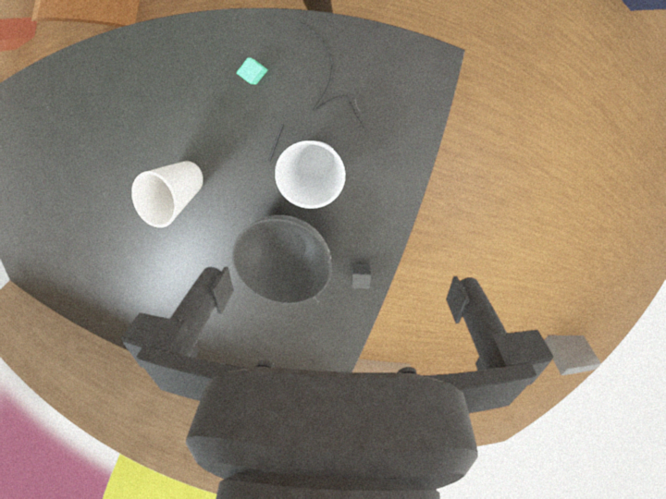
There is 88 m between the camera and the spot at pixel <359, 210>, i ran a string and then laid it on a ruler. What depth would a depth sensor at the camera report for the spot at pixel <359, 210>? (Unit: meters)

It looks closer to 0.436 m, so I'd double-check that 88 m.

